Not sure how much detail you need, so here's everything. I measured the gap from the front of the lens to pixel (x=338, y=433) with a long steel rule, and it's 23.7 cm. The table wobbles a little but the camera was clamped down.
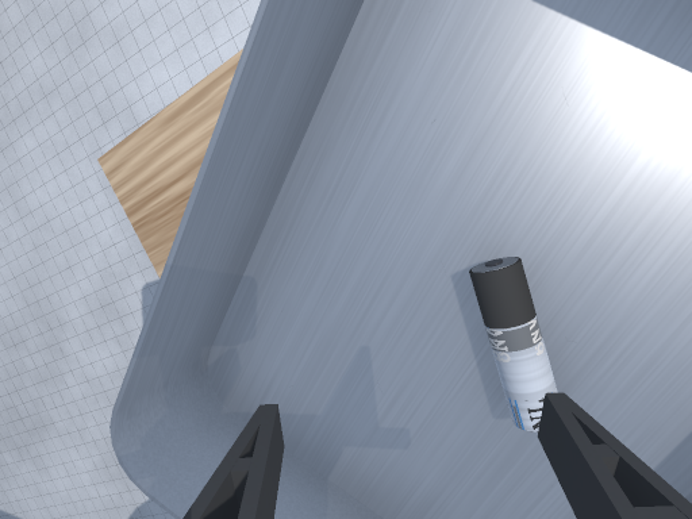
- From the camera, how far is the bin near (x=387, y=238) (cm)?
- 20.5 cm
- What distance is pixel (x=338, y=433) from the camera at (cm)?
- 23.7 cm
